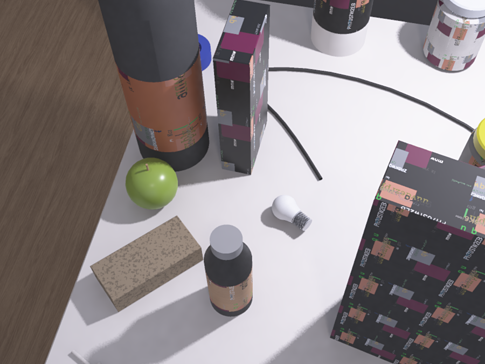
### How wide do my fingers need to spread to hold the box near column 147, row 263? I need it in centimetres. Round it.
6 centimeters

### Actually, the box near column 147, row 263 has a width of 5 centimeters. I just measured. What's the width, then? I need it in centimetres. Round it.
5 centimeters

